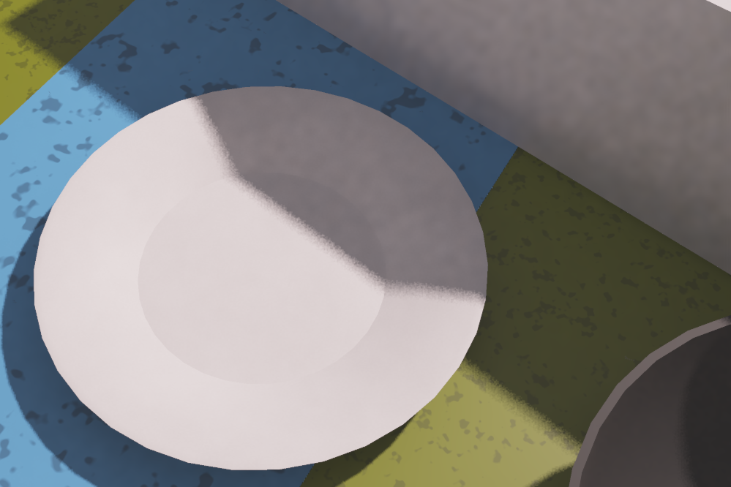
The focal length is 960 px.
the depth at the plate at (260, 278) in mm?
399 mm
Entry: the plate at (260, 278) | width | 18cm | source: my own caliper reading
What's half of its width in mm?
90 mm
